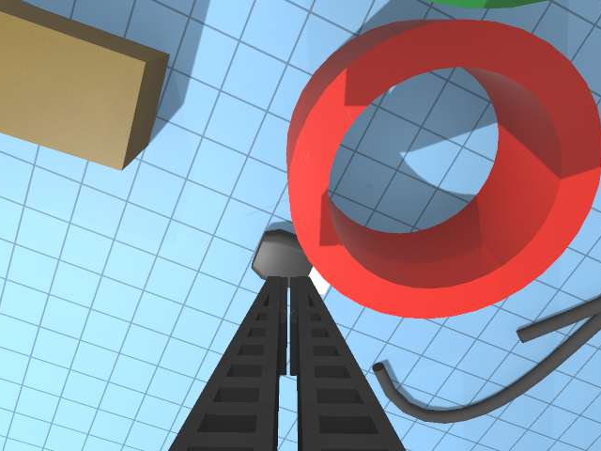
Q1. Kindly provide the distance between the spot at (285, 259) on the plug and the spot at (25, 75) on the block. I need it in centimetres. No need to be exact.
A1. 12

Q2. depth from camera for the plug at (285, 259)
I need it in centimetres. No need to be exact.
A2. 21

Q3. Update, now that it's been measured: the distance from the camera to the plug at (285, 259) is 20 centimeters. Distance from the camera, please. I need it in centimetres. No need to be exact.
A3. 20

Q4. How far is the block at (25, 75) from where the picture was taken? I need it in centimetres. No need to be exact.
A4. 14

